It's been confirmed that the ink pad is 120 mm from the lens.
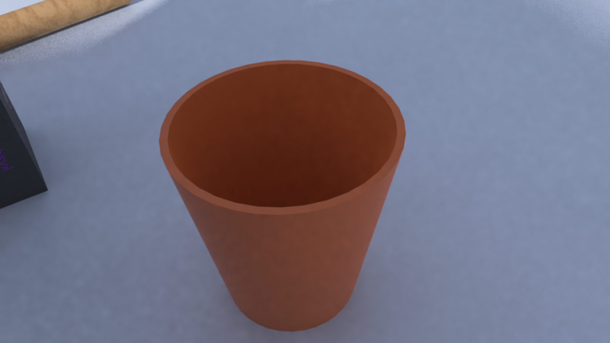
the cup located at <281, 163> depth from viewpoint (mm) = 242
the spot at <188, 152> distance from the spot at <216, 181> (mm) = 27
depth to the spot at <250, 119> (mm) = 224
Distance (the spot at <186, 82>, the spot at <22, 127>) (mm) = 111
